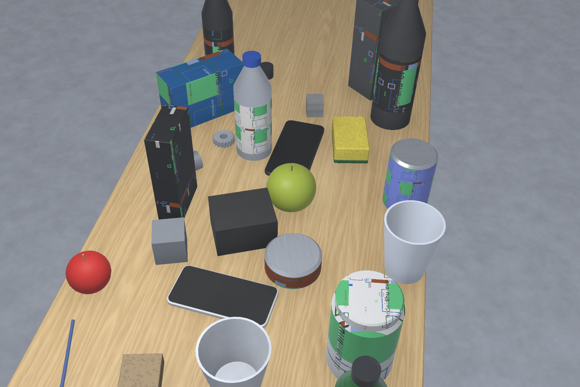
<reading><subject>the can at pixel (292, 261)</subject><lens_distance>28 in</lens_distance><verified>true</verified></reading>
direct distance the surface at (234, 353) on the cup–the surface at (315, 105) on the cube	17 in
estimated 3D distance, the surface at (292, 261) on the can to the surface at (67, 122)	52 in
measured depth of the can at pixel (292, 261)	28 in
